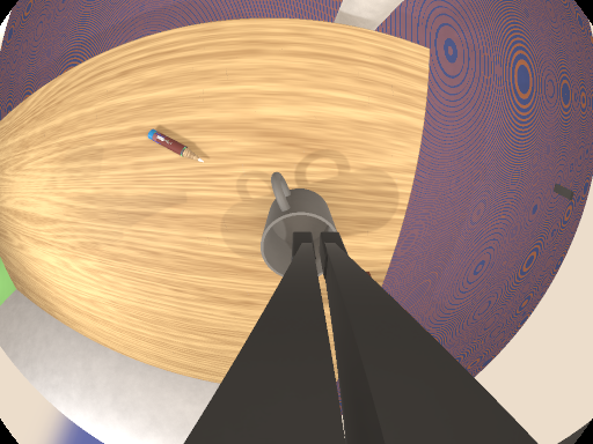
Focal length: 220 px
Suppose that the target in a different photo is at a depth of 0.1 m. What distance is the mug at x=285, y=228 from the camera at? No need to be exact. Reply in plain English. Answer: Looks like 0.31 m.
